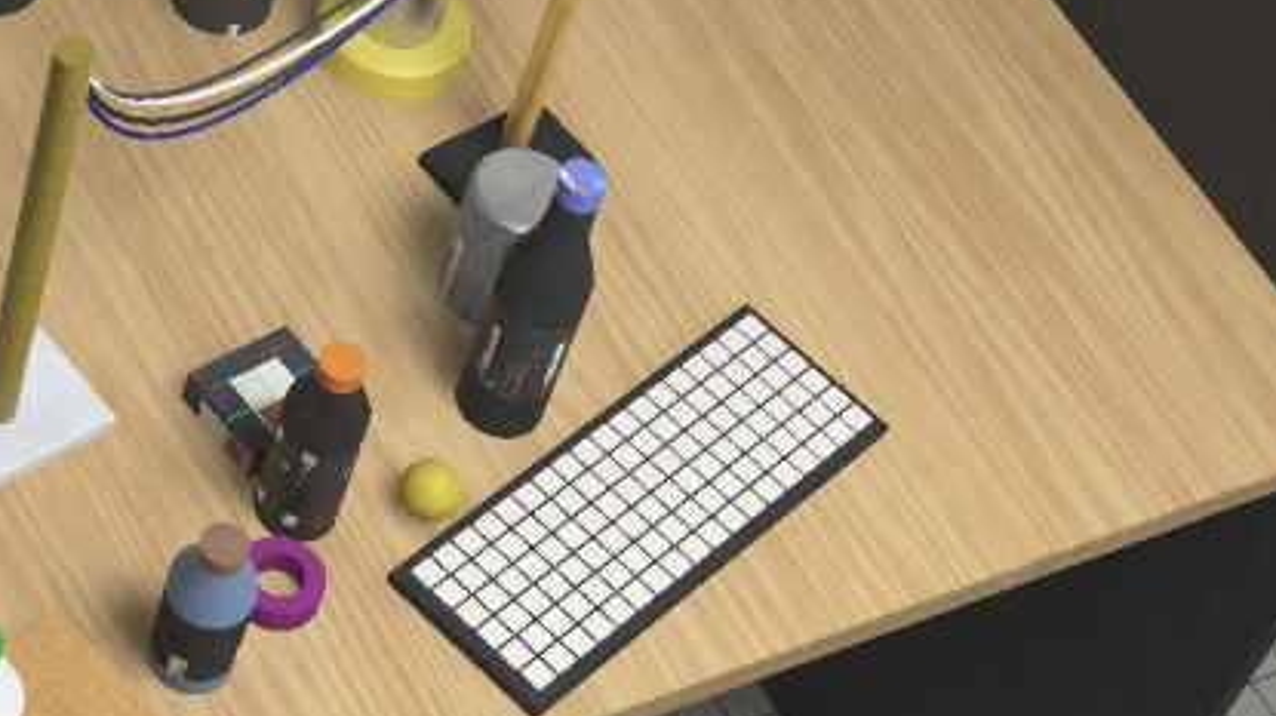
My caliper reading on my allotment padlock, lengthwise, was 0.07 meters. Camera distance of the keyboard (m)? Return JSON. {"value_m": 2.37}
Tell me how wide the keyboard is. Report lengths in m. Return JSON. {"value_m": 0.13}
